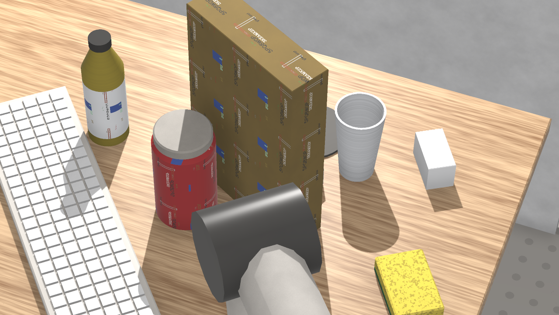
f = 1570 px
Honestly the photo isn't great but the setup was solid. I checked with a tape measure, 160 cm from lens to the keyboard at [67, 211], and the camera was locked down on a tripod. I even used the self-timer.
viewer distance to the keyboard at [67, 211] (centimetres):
160
